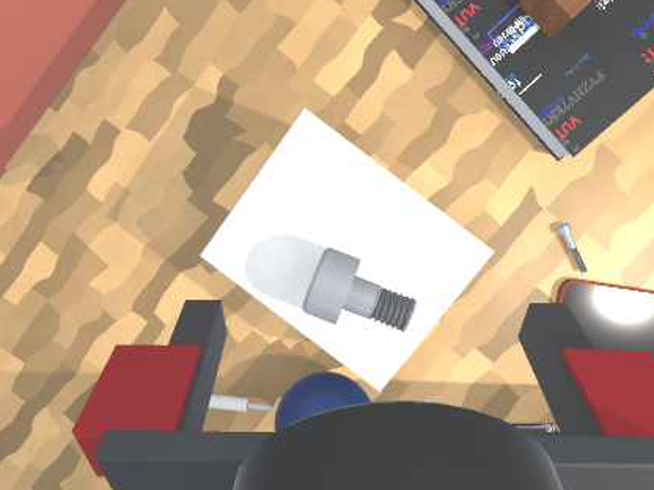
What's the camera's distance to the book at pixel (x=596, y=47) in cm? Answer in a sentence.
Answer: It's roughly 30.9 centimeters from the lens.
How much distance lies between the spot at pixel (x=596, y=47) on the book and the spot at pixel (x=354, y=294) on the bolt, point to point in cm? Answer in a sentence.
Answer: The distance is about 23.6 centimeters.
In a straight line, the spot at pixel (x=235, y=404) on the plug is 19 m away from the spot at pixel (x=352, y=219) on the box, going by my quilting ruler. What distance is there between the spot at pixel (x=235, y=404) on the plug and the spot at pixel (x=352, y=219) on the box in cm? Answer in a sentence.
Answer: I think there's been a mix-up: it looks like 19 centimeters, not 19 m.
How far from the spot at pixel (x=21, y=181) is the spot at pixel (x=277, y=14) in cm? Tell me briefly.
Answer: Somewhere around 24.1 centimeters.
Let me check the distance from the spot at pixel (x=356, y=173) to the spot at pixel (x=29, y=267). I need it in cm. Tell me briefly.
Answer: 28.8 centimeters
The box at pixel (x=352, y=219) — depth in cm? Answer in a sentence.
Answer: It's roughly 26.3 centimeters from the lens.
